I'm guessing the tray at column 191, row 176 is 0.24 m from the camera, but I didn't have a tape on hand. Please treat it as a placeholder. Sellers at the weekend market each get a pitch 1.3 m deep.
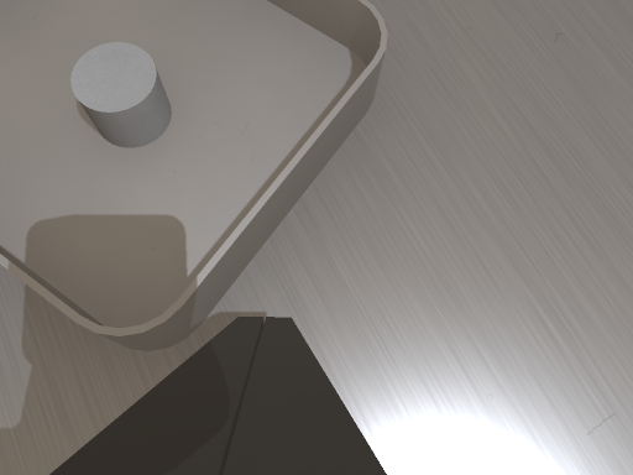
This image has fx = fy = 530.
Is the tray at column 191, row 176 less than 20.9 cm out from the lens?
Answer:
yes
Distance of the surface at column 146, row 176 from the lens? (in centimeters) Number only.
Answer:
17.5
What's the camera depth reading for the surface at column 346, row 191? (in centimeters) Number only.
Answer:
17.9
